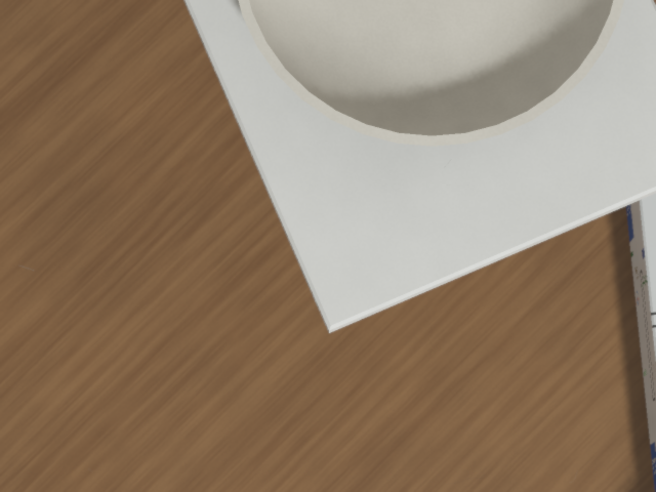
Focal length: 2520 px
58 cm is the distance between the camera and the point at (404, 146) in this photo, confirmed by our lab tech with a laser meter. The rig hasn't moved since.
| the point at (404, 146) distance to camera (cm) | 58 |
